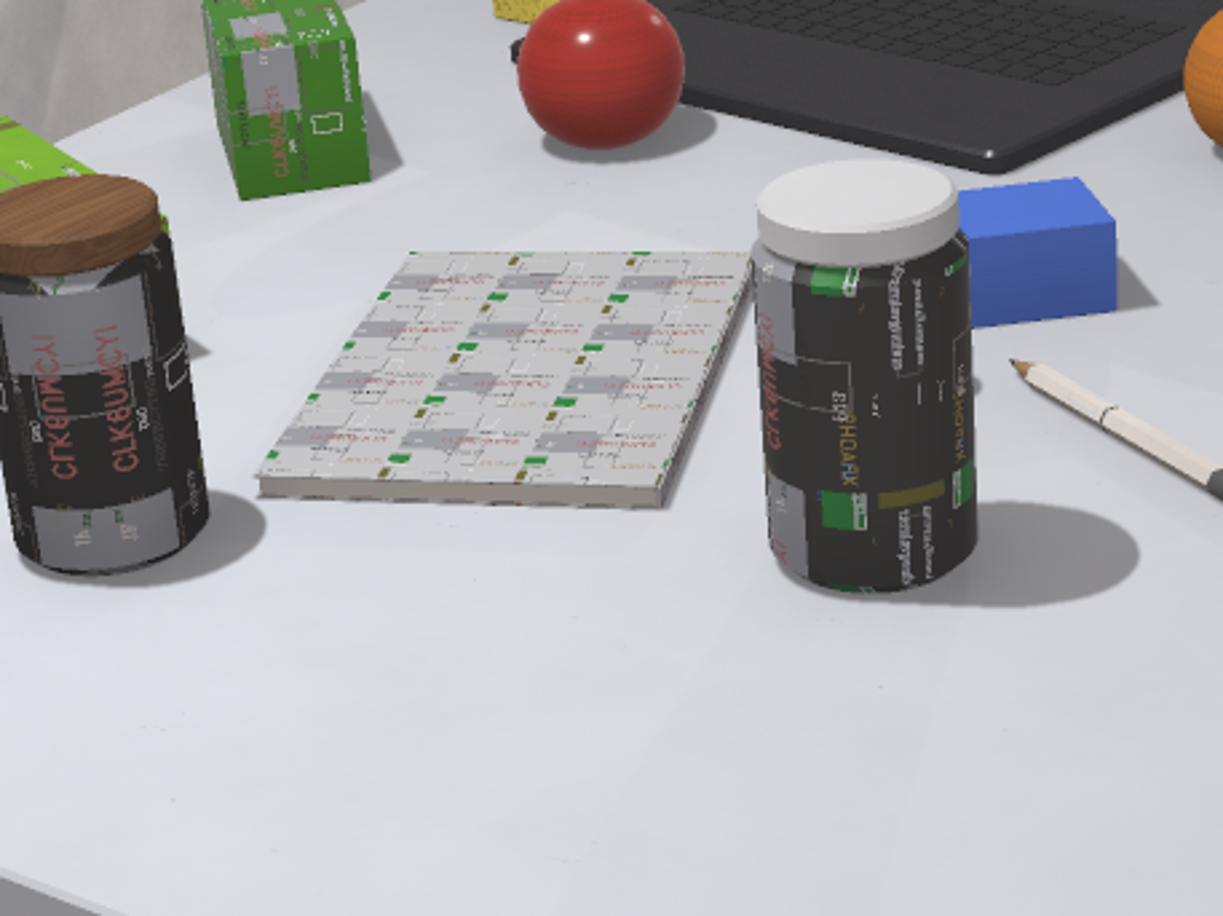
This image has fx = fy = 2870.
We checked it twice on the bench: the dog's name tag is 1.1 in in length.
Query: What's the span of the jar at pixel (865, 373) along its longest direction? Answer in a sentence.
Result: The span of the jar at pixel (865, 373) along its longest direction is 5.8 in.
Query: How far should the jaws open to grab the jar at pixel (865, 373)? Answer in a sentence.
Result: The width across the jar at pixel (865, 373) works out to 2.8 in.
